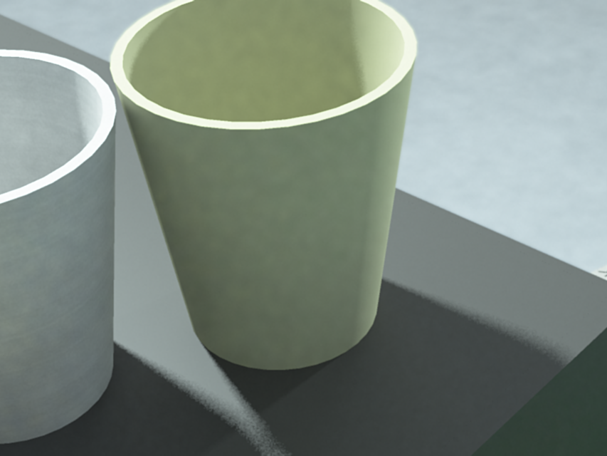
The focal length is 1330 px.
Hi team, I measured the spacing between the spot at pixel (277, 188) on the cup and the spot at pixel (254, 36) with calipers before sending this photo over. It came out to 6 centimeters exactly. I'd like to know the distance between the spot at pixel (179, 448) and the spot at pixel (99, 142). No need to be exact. roughly 7 centimeters
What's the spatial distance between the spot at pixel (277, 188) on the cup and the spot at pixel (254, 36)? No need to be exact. 6 centimeters
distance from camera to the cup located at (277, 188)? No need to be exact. roughly 27 centimeters
